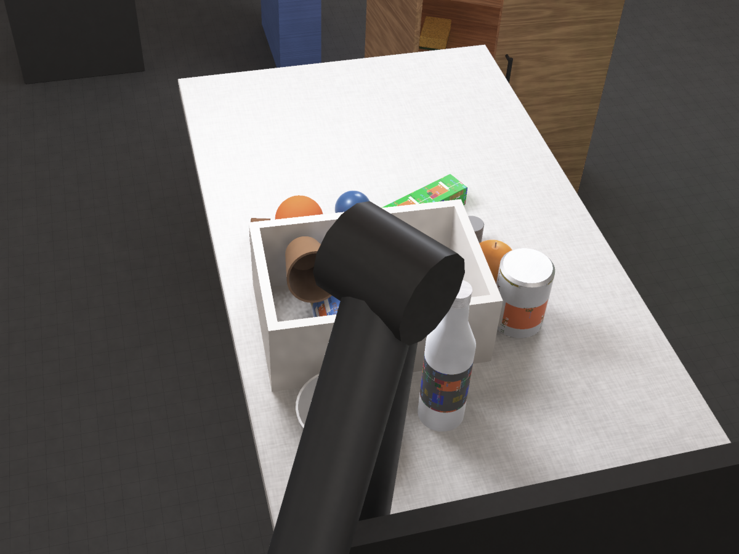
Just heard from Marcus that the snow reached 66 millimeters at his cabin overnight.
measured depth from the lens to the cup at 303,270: 1357 millimeters
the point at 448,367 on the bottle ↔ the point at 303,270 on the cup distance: 290 millimeters
